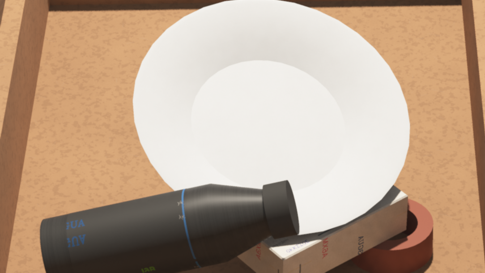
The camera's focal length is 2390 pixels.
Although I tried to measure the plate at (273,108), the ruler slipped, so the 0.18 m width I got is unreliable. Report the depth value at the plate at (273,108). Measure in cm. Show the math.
Real size: about 15.9 cm
Edges: (142, 63), (405, 157)
Size in pixels = sqrt((405 - 142)^2 + (157 - 63)^2) = 279 px
Distance = focal length * real size / size in pixels = 2390 * 15.9 / 279 = 136.2 cm
